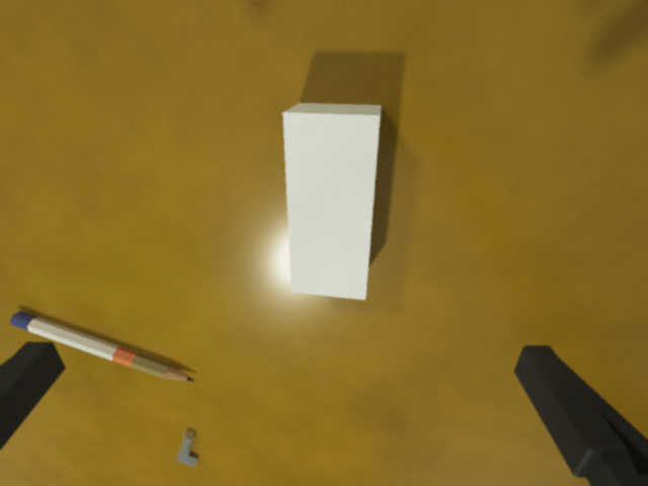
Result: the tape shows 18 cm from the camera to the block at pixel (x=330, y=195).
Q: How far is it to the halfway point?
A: Going by the figure you gave, it's 9 cm.
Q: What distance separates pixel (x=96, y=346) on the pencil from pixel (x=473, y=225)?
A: Straight line: 31.5 cm.
